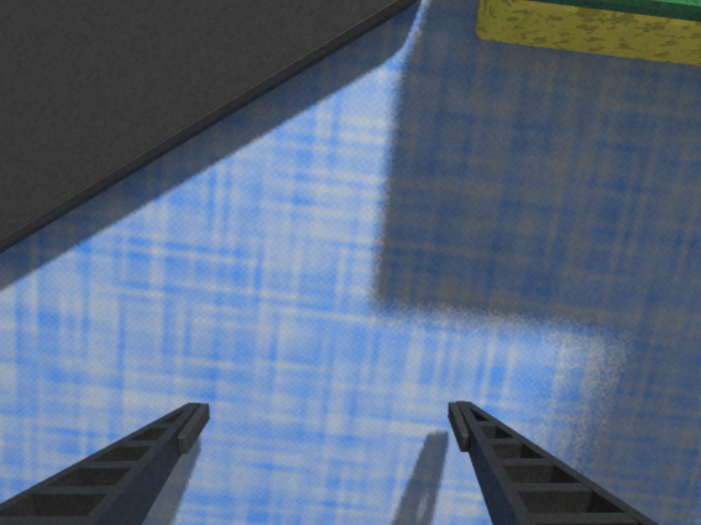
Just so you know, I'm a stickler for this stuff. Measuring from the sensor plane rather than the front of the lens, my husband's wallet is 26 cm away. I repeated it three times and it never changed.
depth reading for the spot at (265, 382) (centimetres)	14.7
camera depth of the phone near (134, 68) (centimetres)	12.3
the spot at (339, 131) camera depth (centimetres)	13.2
